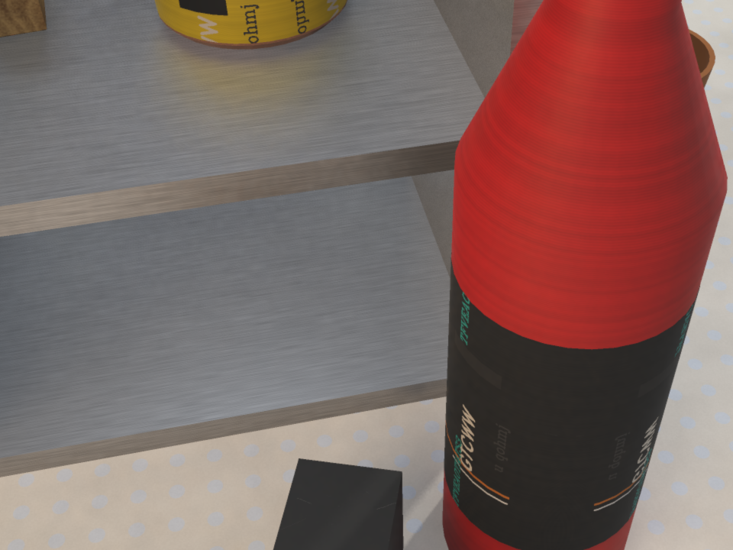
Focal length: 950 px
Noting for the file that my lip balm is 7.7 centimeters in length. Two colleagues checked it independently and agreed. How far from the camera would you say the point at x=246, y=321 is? 46.8 centimeters.
